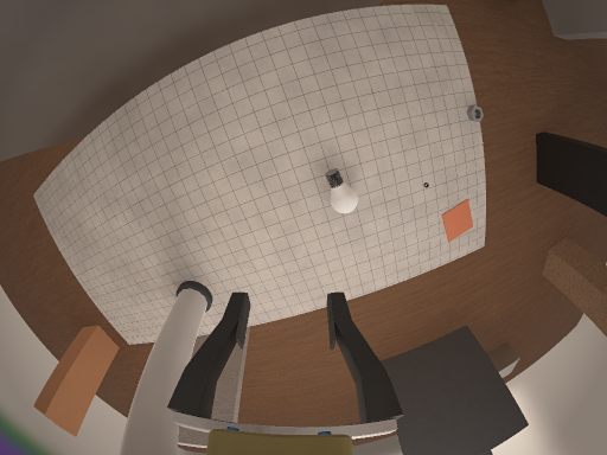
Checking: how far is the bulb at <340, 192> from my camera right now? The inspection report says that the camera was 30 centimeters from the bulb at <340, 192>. 30 centimeters.
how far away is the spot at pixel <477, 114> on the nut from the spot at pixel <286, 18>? Roughly 43.1 centimeters.
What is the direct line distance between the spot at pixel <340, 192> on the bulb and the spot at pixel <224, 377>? Roughly 87.3 centimeters.
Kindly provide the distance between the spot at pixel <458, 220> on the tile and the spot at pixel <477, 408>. Roughly 114.1 centimeters.
